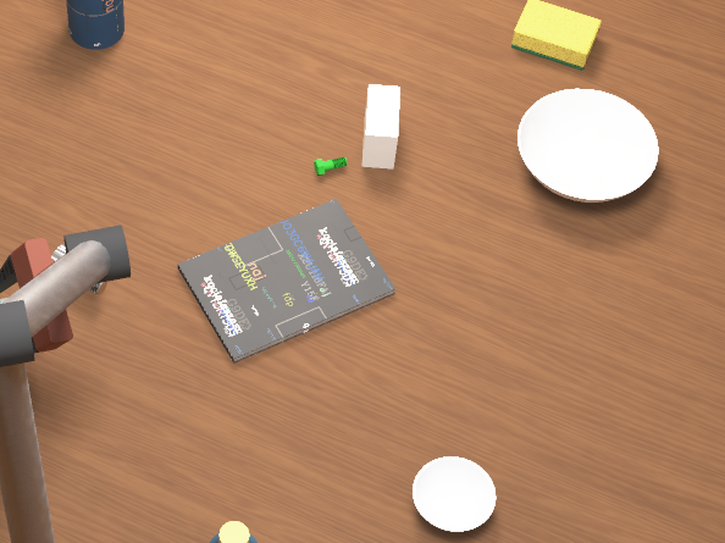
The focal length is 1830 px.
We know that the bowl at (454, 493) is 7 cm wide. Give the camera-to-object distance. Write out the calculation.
Actual size ≈ 7.0 cm (as stated)
Opposite edges: (413, 494), (494, 494)
Size in pixels = 494 - 413 = 81 px
Distance from the camera = focal length × actual size / size in pixels = 1830 × 7.0 / 81 = 158.1 cm
